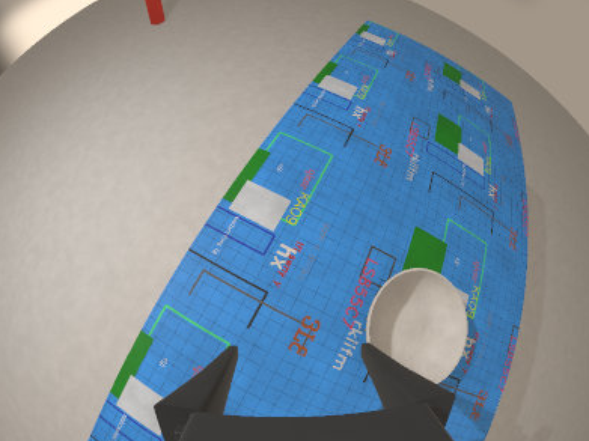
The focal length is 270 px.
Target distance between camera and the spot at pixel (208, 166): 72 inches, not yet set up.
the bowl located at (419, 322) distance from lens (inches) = 13
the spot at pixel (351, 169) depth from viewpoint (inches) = 16
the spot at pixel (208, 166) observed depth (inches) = 47
